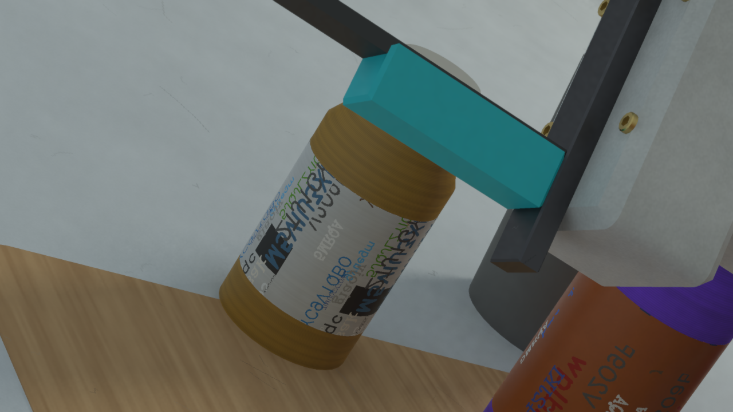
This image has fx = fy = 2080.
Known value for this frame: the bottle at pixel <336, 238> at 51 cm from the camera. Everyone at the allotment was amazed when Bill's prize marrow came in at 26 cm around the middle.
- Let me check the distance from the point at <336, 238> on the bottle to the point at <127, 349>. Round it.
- ~6 cm.
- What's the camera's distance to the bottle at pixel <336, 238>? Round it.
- 51 cm.
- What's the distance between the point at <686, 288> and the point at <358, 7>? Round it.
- ~34 cm.
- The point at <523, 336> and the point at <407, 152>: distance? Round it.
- ~12 cm.
